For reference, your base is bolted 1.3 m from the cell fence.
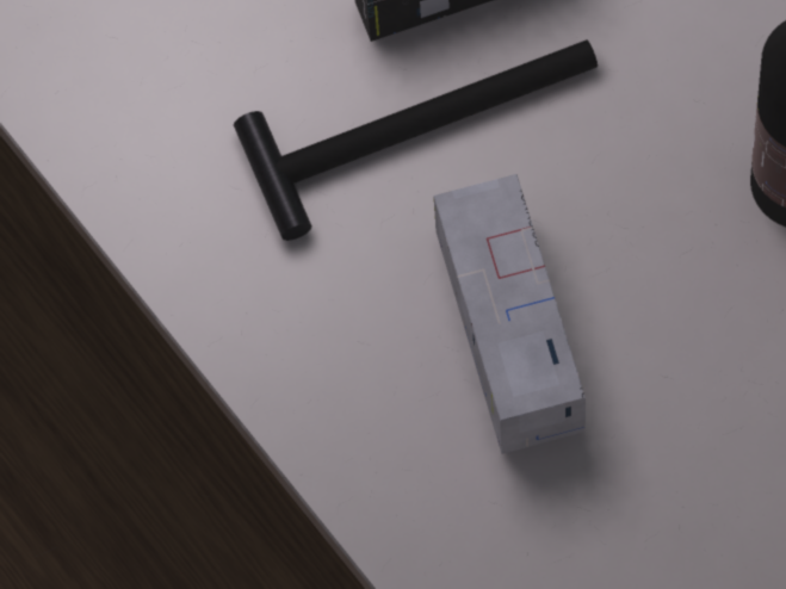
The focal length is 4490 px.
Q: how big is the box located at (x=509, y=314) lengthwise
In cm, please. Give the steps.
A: Distance from the camera ≈ 362.1 cm
Edges: (472, 185), (547, 440)
Apparent size = sqrt((547 - 472)^2 + (440 - 185)^2) = 266 px
True size = distance from the camera * apparent size / focal length = 362.1 * 266 / 4490 = 21.5 cm
